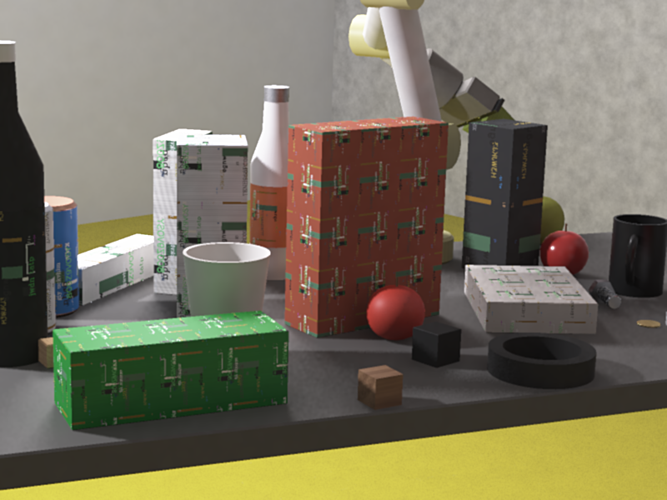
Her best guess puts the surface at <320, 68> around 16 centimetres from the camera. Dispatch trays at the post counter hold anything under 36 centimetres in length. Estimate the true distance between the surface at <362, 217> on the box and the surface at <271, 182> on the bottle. About 22.8 centimetres
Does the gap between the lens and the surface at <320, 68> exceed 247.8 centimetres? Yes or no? Yes
